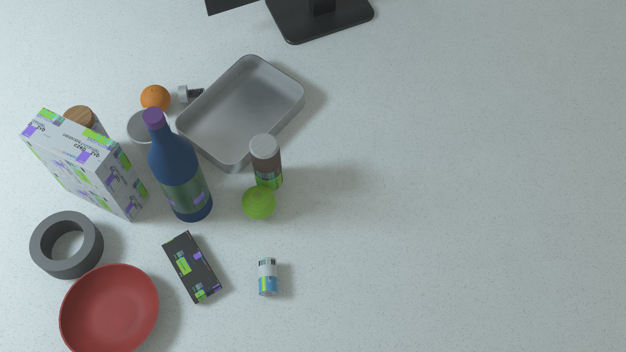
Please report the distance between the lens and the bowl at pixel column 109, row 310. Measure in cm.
98.2 centimeters.
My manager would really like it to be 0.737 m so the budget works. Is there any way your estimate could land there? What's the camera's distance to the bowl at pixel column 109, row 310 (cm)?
98.2 centimeters.
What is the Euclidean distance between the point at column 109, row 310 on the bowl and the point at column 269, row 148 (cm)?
39.4 centimeters.
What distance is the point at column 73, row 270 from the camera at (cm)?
98.4 centimeters.
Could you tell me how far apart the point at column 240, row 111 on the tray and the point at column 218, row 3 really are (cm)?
23 centimeters.
